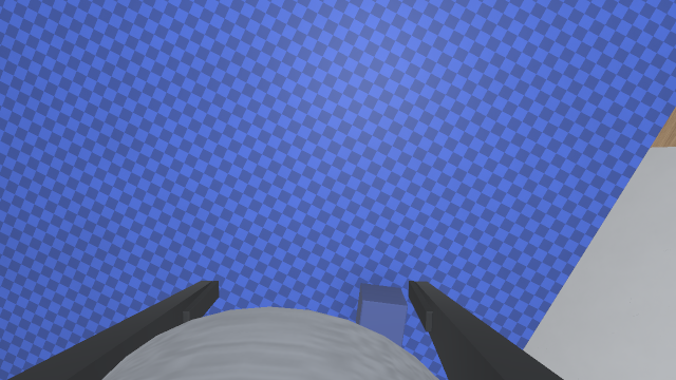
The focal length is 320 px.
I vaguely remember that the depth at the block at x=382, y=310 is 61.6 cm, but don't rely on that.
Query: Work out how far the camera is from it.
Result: Roughly 28.4 cm.
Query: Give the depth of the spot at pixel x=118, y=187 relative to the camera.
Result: It's about 32.2 cm away.
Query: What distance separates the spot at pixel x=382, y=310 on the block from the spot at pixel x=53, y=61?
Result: Around 39.9 cm, point to point.
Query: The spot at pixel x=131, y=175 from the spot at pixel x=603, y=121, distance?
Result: Around 46.7 cm, point to point.
